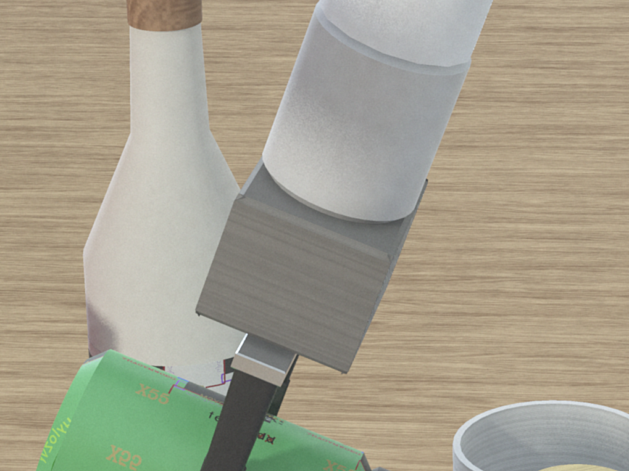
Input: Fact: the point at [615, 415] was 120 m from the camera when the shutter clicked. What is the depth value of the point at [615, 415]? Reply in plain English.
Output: I think there's been a mix-up: it looks like 119.4 cm, not 120 m.
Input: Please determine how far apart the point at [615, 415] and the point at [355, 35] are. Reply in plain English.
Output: I get 35.5 cm.
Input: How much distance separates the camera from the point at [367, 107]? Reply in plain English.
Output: Maybe 89.5 cm.
